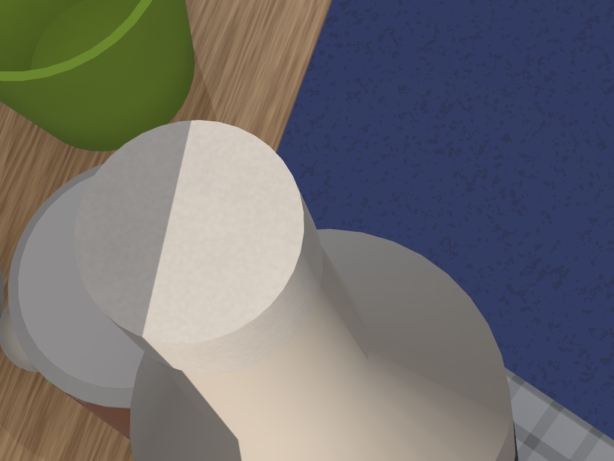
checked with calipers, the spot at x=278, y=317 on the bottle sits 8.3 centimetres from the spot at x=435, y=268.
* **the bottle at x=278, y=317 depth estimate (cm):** 14.4
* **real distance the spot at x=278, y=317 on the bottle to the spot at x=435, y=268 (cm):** 8.3
